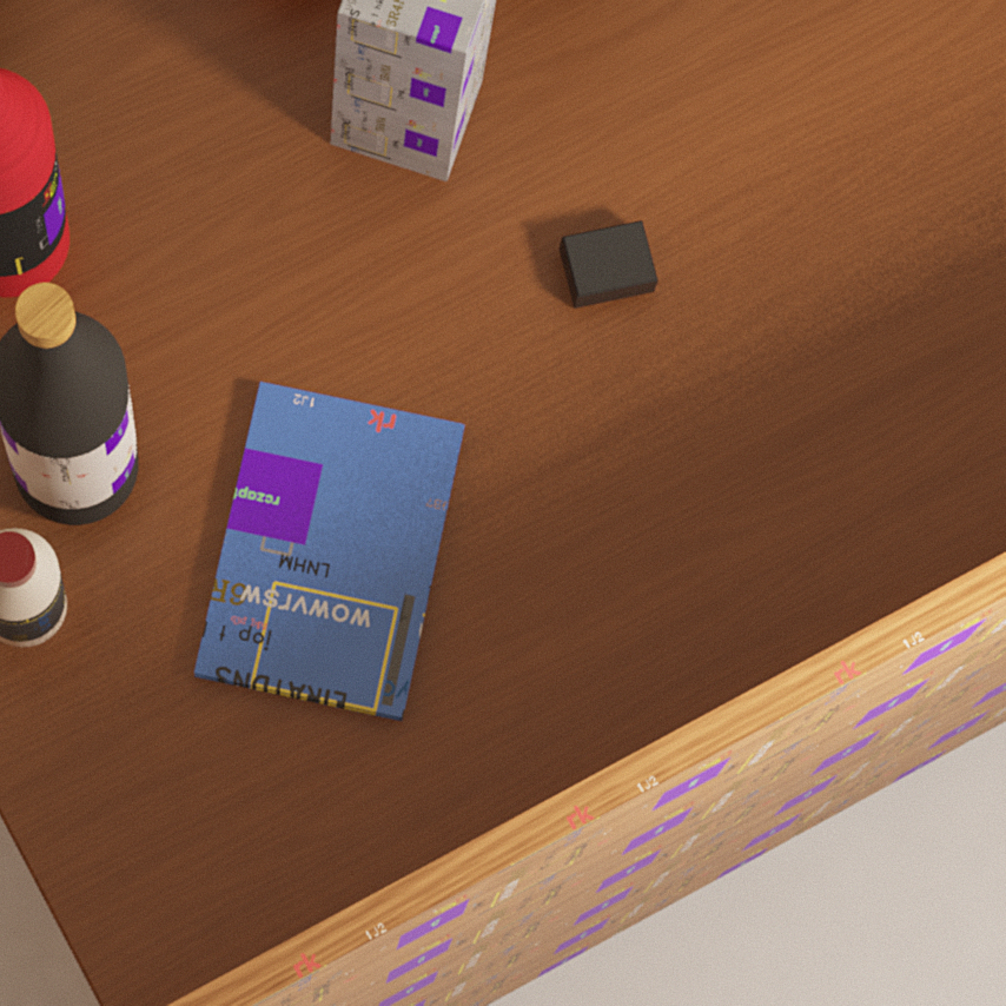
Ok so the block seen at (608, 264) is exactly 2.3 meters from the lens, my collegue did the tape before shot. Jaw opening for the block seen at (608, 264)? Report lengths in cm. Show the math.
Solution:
Depth ≈ 230.0 cm, as given
Opposite edges: (566, 273), (650, 255)
Apparent span = √((650 − 566)² + (273 − 255)²) = 86 px
Focal length ≈ 3350 px
Physical span = depth × apparent span ÷ focal length = 230.0 × 86 ÷ 3350 = 5.9 cm
